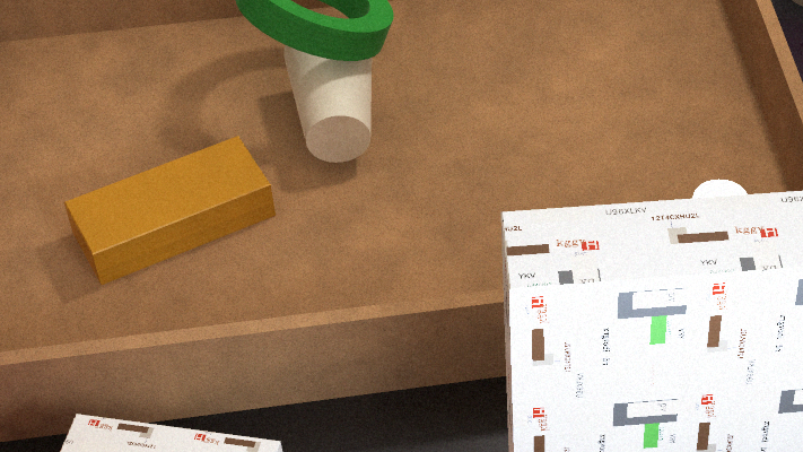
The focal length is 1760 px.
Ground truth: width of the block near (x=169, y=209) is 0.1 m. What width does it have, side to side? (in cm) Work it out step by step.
True span ~ 10.0 cm (your figure)
There's nothing to calculate: the width is 10.0 cm.
